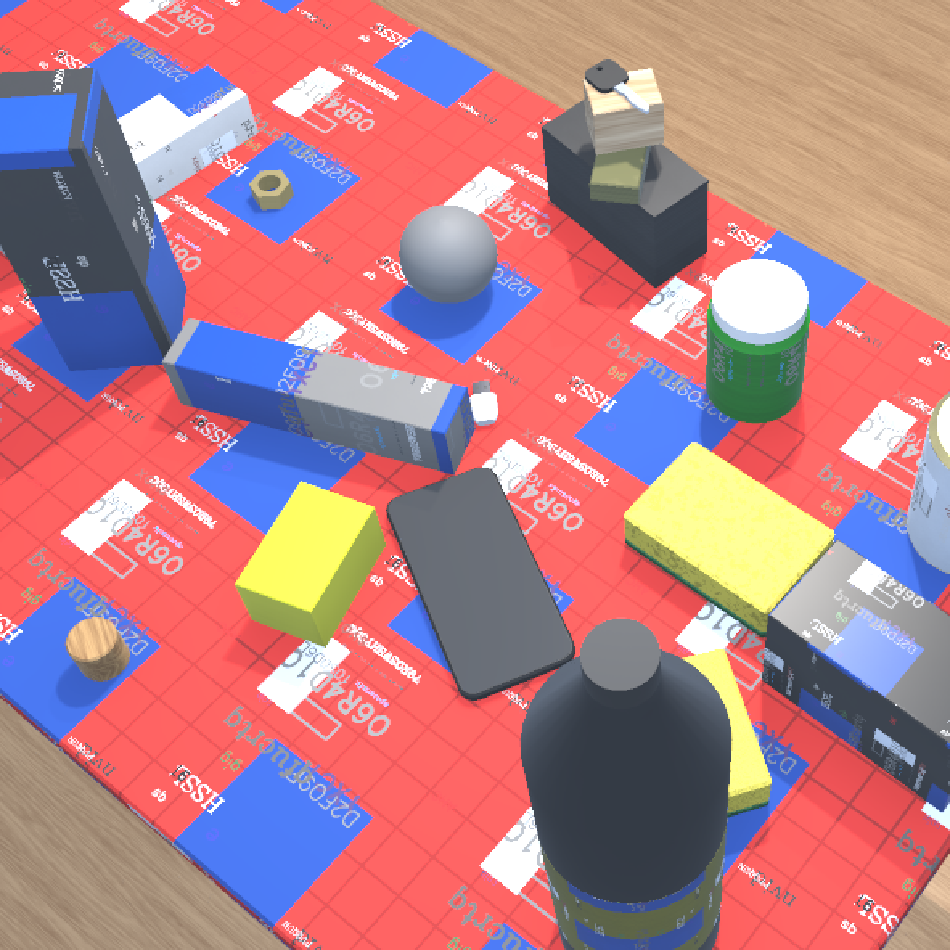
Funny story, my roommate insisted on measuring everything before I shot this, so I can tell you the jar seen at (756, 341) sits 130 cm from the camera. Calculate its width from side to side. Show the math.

Distance from the camera = 130.0 cm (from the question)
Edges: (708, 338), (806, 342)
Apparent span = sqrt((806 - 708)^2 + (342 - 338)^2) = 98 px
Focal length ≈ 1530 px
Actual span = distance from the camera * apparent span / focal length = 130.0 * 98 / 1530 = 8.3 cm
